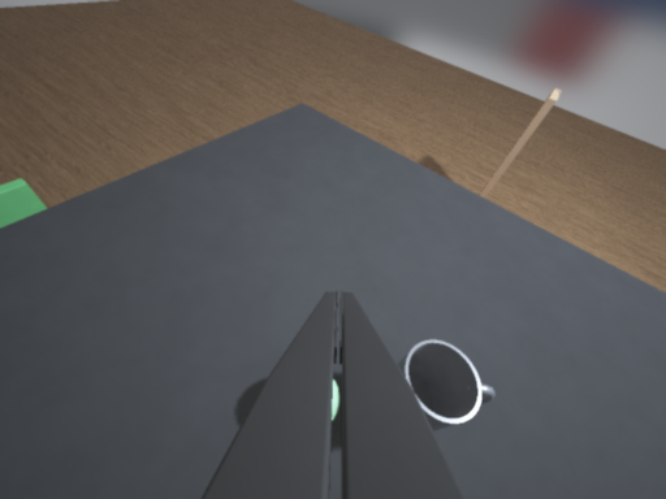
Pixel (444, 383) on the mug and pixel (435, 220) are 34.2 centimetres apart.
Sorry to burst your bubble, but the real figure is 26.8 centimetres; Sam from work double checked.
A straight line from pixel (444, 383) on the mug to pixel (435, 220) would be 26.8 centimetres long.
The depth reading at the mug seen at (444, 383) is 26.4 centimetres.
